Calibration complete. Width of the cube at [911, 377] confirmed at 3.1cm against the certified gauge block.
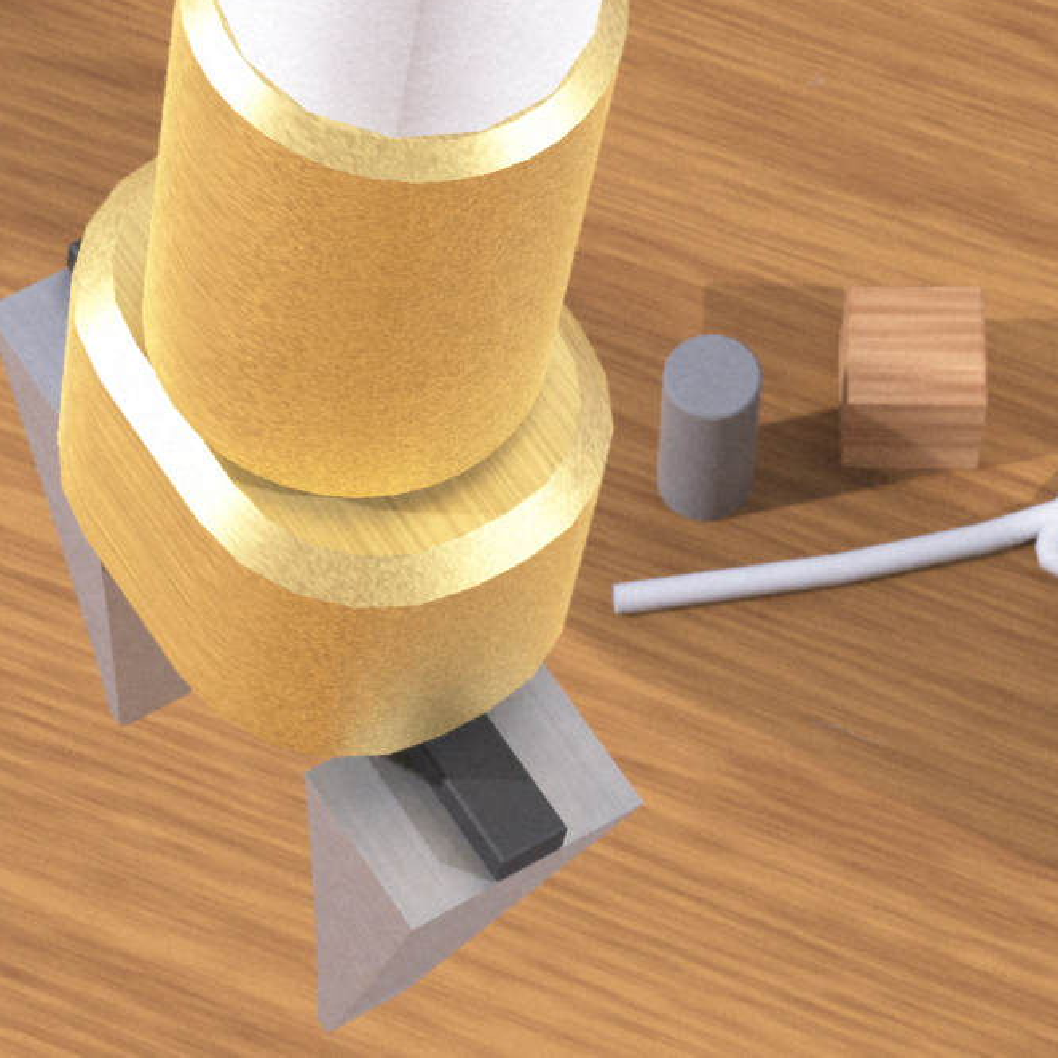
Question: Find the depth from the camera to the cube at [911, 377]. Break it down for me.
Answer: Actual size ≈ 3.1 cm (from the question)
Edges: (840, 376), (985, 376)
Apparent size = 985 - 840 = 145 px
Focal length ≈ 5360 px
Depth = focal length · actual size / apparent size = 5360 · 3.1 / 145 = 114.6 cm
